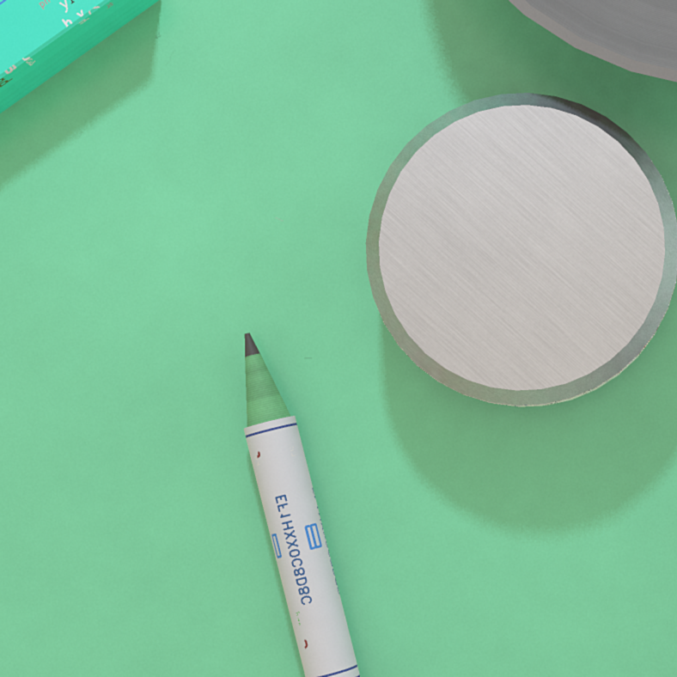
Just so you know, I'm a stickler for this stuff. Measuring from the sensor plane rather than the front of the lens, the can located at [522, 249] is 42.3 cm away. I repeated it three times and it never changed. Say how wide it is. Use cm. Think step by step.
Depth = 42.3 cm, as given
Edge pixels: (383, 179), (661, 318)
Apparent span = √((661 - 383)² + (318 - 179)²) = 311 px
Focal length ≈ 2010 px
True span = depth · apparent span / focal length = 42.3 · 311 / 2010 = 6.5 cm
